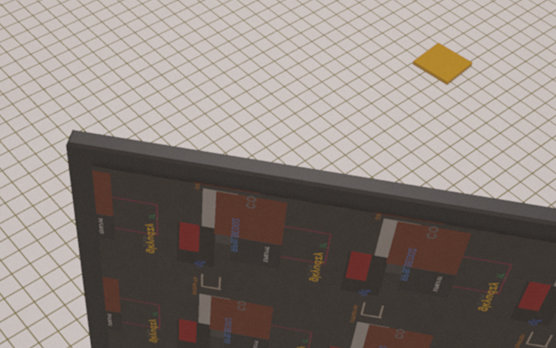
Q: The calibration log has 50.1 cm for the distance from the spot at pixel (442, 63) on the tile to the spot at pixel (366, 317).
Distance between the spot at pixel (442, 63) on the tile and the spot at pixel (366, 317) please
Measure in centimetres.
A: 50.1 cm
